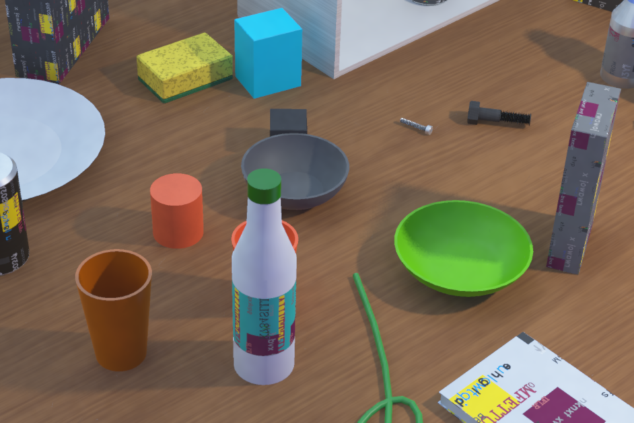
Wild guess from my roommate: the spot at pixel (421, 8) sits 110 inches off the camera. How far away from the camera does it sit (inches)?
71.7

